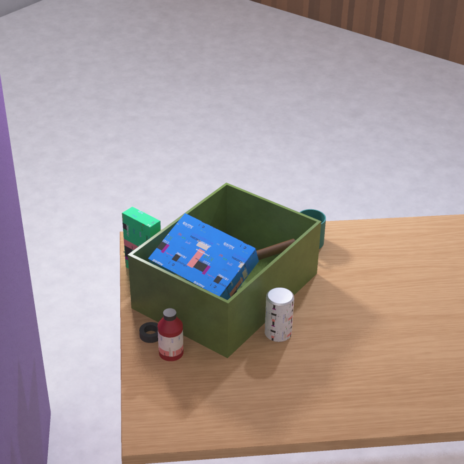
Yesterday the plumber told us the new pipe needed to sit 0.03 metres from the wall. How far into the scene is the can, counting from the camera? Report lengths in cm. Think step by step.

Real span ~ 13.3 cm
Edges: (278, 341), (280, 288)
Apparent span = sqrt((280 - 278)**2 + (341 - 288)**2) = 53 px
Focal length ~ 920 px
Distance = focal length * real span / apparent span = 920 * 13.3 / 53 = 230.9 cm
